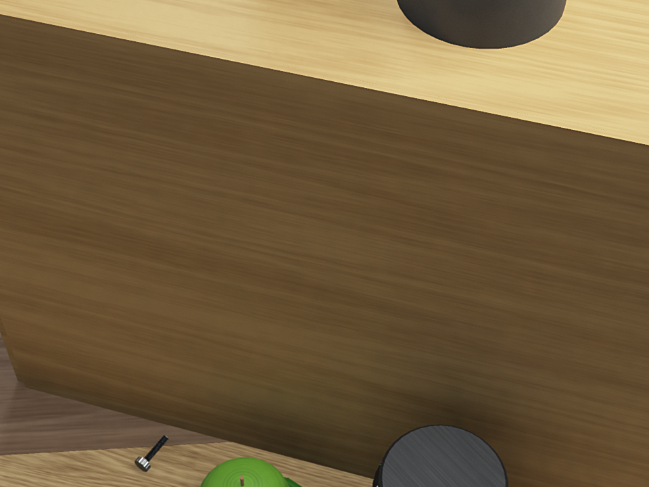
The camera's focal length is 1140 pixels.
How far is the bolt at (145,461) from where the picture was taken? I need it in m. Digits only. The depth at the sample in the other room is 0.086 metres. 0.827
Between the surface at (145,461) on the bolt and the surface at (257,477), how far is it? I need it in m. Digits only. 0.105
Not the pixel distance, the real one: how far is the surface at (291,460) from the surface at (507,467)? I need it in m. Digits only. 0.166
